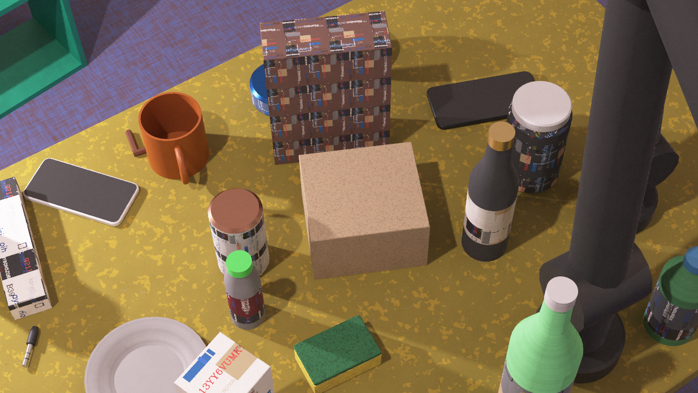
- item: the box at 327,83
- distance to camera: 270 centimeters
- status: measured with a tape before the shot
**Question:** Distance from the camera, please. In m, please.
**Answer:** 2.7

